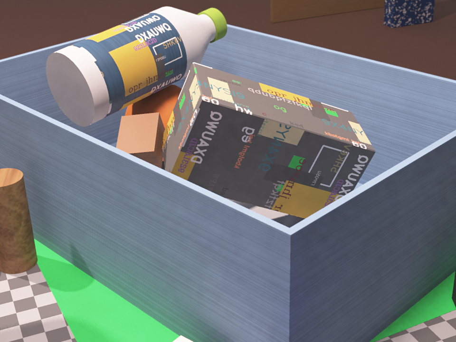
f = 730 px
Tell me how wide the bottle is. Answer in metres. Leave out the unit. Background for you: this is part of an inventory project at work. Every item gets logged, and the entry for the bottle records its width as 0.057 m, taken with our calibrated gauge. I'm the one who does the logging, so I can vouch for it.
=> 0.057
